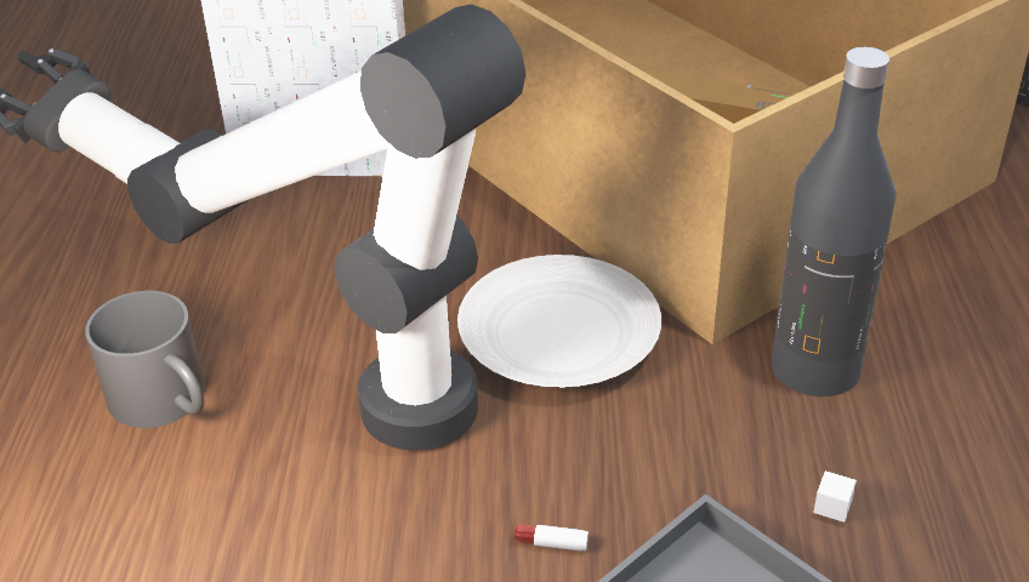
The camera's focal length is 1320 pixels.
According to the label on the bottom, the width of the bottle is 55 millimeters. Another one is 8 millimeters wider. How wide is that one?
63 millimeters
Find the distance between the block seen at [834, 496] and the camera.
748 millimeters
